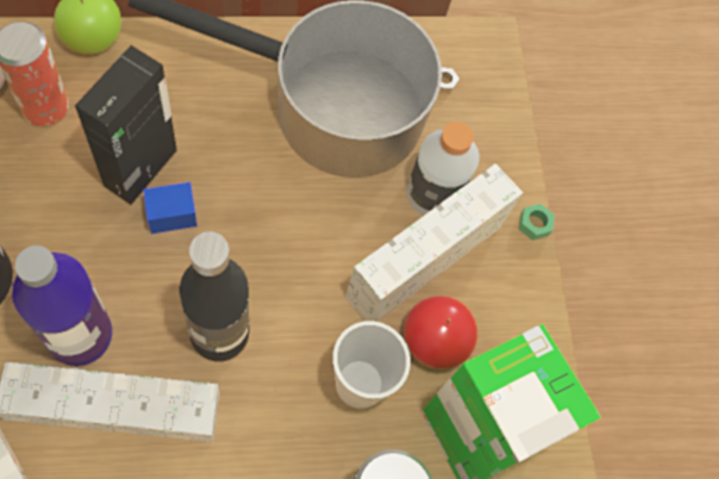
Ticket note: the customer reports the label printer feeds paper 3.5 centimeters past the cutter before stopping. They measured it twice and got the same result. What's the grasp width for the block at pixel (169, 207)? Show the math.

Depth ≈ 90.3 cm
Edge pixels: (147, 211), (193, 204)
Size in the image = √((193 - 147)² + (211 - 204)²) = 47 px
Focal length ≈ 880 px
True size = depth · size in the image / focal length = 90.3 · 47 / 880 = 4.8 cm
